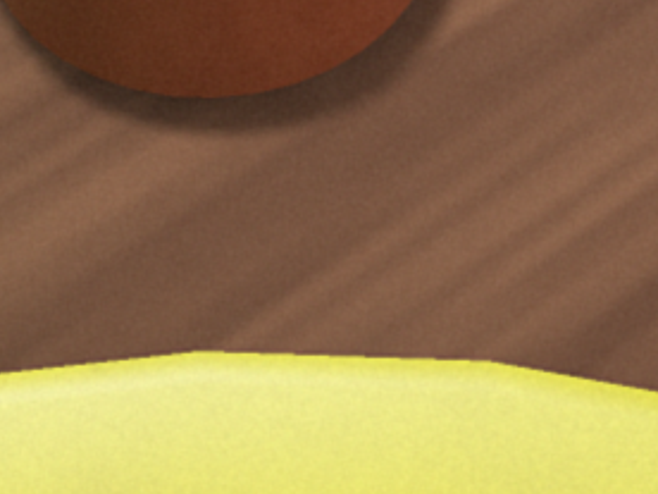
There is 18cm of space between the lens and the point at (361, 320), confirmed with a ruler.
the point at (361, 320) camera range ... 18cm
